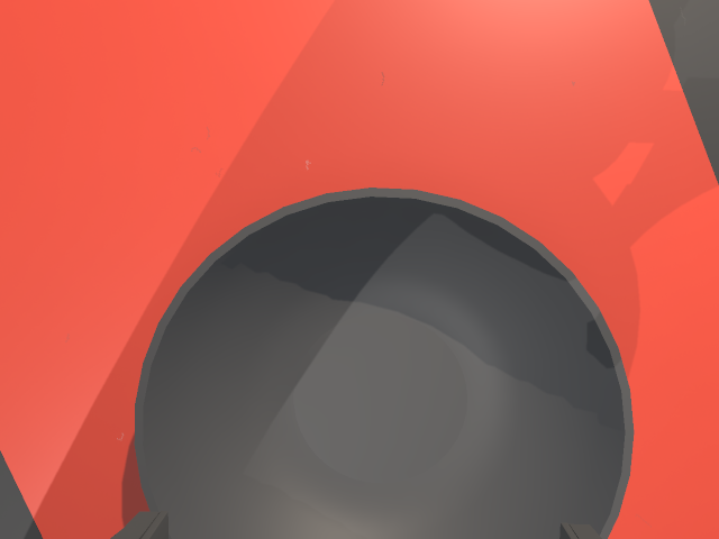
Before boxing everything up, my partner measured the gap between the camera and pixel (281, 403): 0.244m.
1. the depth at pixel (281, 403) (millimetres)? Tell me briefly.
244 millimeters.
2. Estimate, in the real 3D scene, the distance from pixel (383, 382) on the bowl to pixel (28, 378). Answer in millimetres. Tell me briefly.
I get 154 millimeters.
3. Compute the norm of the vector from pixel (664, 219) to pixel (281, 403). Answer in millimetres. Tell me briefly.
Straight line: 175 millimeters.
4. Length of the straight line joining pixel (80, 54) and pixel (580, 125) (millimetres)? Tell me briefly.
206 millimeters
